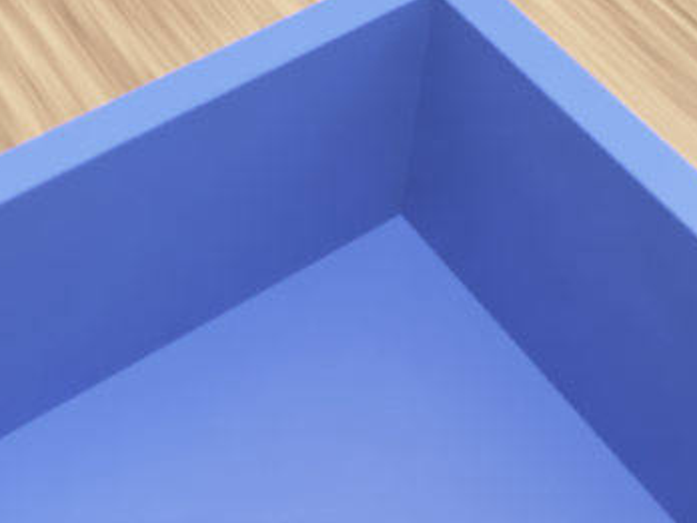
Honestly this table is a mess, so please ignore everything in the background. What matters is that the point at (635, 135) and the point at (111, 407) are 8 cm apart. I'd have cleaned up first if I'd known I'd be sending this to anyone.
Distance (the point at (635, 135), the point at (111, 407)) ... 8 cm
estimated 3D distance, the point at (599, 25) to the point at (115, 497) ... 12 cm
